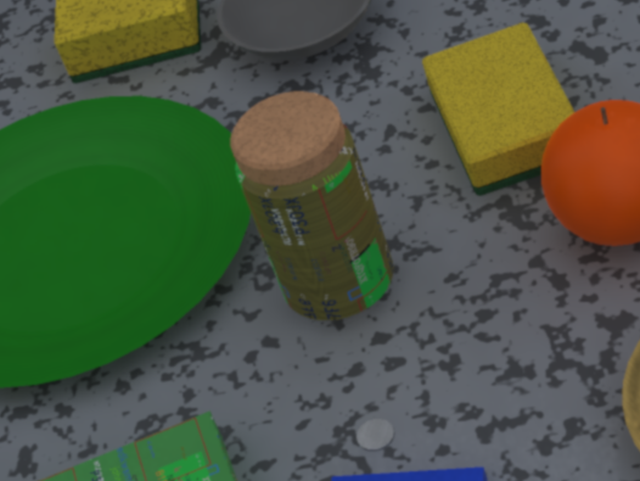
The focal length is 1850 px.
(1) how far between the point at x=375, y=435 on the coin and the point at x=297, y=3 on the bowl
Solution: around 37.2 cm
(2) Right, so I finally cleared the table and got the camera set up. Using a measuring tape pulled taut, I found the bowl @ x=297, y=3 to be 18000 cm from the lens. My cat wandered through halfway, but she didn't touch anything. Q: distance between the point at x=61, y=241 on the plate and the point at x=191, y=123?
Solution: around 10.9 cm
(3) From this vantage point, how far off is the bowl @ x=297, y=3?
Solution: I think there's been a mix-up: it looks like 120.8 cm, not 18000 cm.
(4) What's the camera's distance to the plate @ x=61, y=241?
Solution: around 110.3 cm
